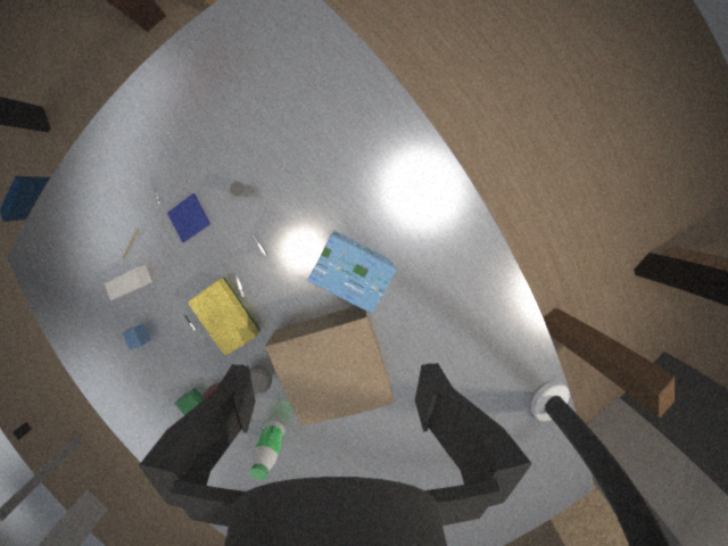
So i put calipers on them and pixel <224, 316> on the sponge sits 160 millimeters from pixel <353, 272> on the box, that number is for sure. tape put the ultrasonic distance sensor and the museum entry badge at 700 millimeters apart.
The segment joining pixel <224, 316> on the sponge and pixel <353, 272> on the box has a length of 160 millimeters.
